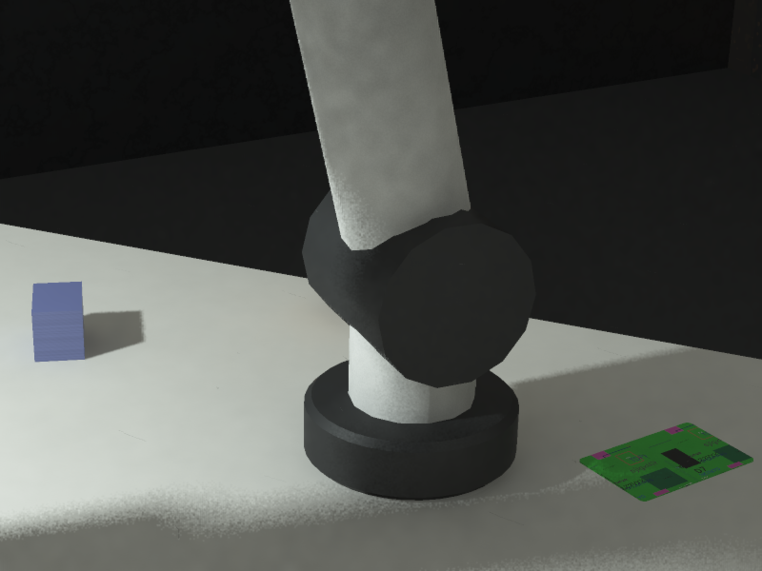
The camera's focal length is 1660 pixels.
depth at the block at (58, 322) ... 40.2 in.
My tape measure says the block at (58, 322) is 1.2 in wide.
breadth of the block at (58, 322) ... 1.2 in.
